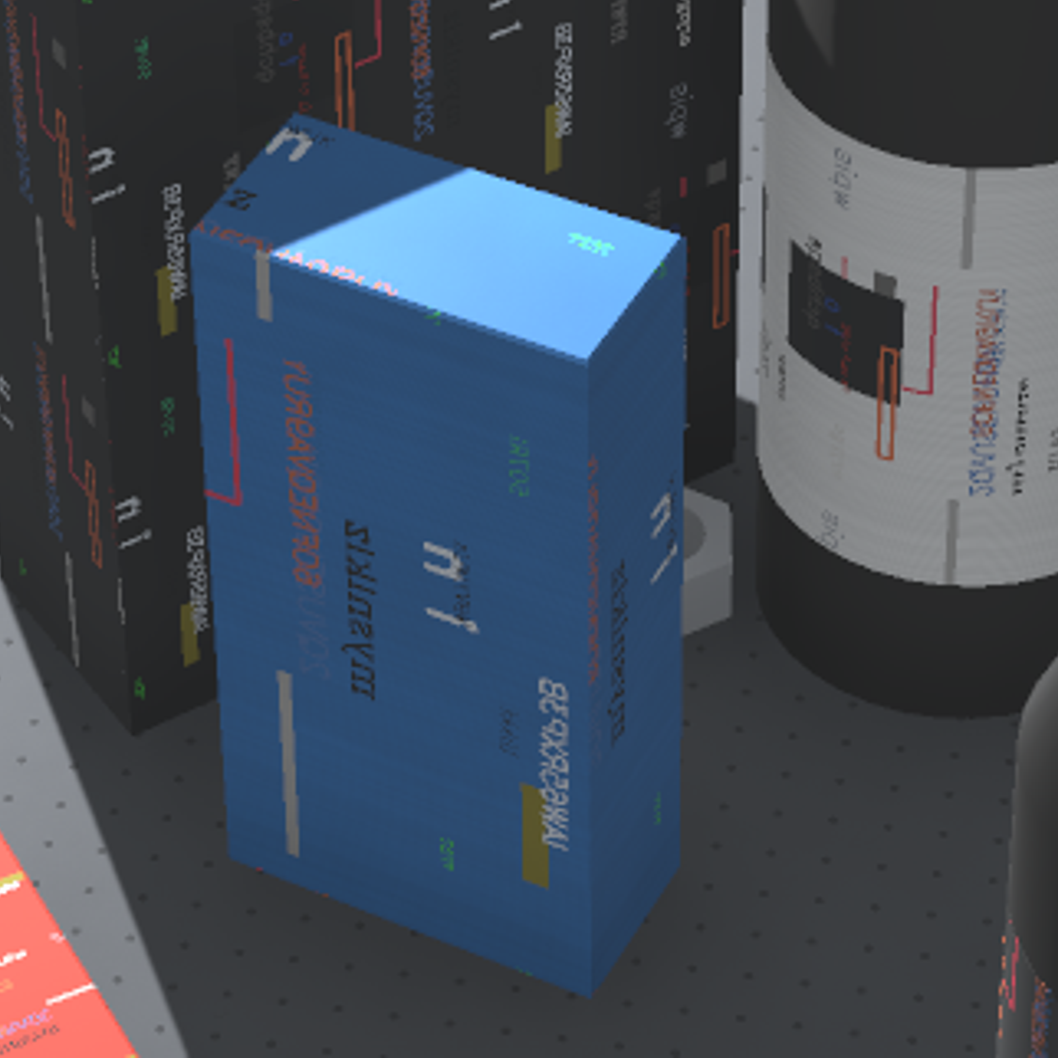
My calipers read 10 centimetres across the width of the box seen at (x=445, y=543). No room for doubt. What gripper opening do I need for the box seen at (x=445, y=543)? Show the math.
Real size = 10.0 cm (given)
There's nothing to calculate: the width is 10.0 cm.
